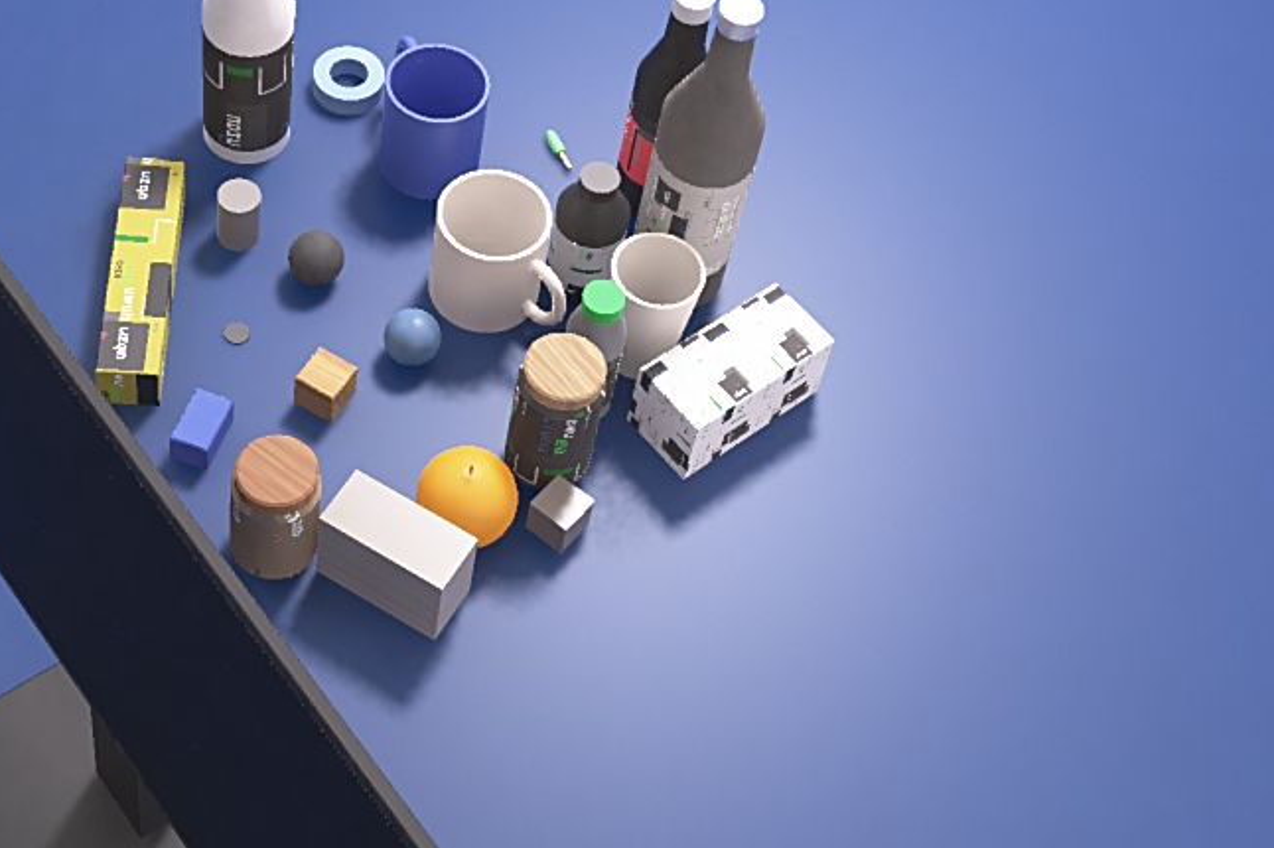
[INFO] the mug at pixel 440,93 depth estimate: 1.9 m.
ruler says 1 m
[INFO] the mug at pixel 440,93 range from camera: 1 m.
